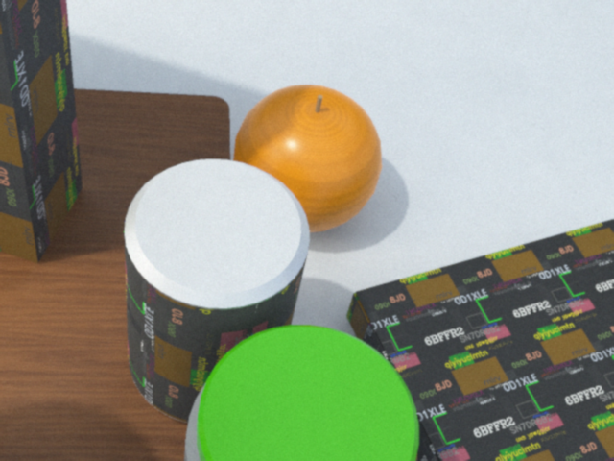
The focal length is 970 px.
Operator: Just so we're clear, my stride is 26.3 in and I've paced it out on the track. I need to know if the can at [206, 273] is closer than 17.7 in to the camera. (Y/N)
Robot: Y
